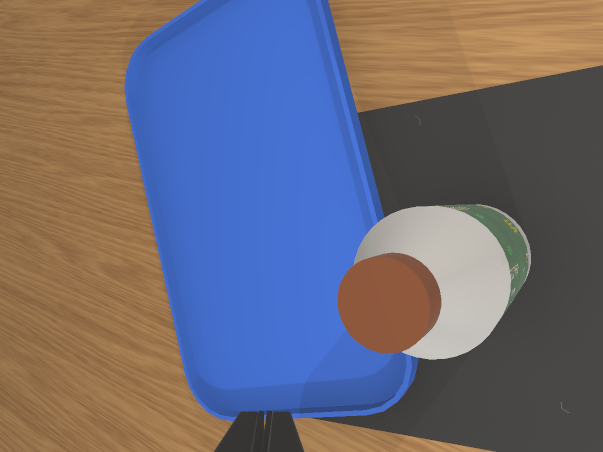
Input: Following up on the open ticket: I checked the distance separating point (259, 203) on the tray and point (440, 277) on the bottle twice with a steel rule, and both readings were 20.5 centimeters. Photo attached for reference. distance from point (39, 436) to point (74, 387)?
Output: In the real scene, point (39, 436) and point (74, 387) are separated by 9.5 centimeters, point to point.
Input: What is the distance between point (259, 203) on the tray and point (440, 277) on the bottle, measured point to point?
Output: Point (259, 203) on the tray and point (440, 277) on the bottle are 20.5 centimeters apart.
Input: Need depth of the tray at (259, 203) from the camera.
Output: Along the camera's viewing axis, the tray at (259, 203) is 34.1 centimeters out.
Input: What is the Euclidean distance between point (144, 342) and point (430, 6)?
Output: The vector from point (144, 342) to point (430, 6) has a length of 34.7 centimeters.
